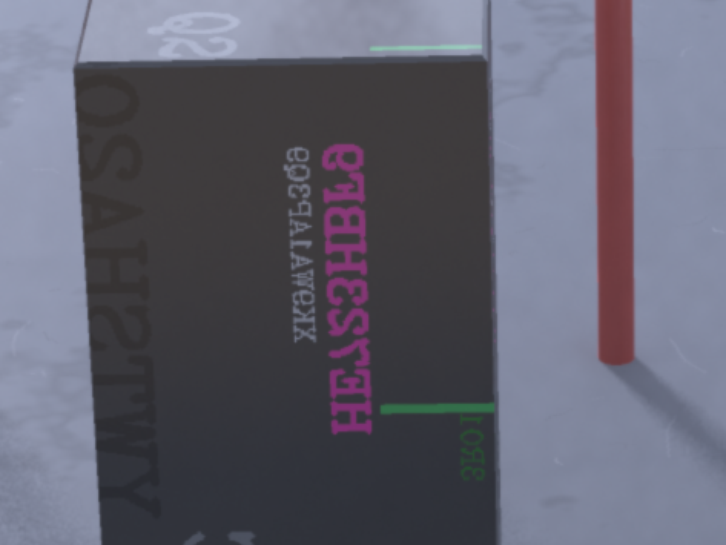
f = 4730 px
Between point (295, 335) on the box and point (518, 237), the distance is 23.8 cm.
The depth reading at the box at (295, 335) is 74.8 cm.
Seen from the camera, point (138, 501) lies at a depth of 76.1 cm.
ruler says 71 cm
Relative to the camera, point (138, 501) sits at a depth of 71 cm.
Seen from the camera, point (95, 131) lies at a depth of 68.6 cm.
